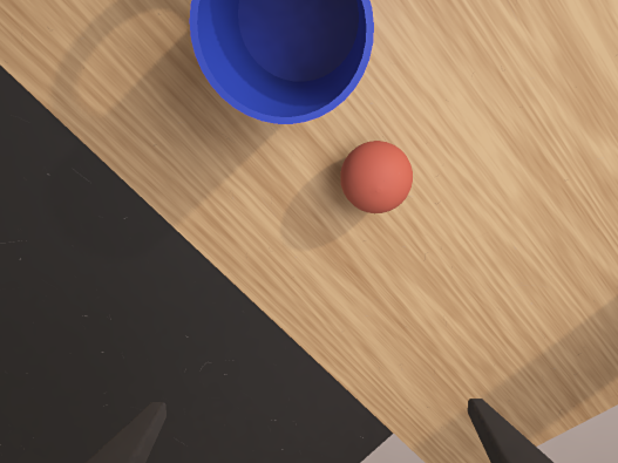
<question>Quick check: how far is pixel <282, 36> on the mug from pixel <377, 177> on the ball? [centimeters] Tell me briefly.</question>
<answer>About 9.5 centimeters apart.</answer>
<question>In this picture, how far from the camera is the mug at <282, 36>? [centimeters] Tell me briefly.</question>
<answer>Approximately 29.3 centimeters.</answer>
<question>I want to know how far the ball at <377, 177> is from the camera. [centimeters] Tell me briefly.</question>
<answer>28.6 centimeters, roughly.</answer>
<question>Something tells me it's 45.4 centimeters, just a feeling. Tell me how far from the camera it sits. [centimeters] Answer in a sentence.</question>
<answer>It's about 28.6 centimeters away.</answer>
